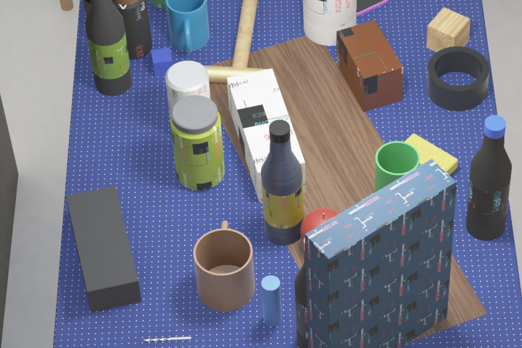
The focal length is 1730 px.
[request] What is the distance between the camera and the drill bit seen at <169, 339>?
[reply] ~249 centimetres
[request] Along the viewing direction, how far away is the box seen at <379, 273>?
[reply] ~230 centimetres
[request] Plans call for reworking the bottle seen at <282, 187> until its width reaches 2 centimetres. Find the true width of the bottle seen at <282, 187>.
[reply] ~6 centimetres
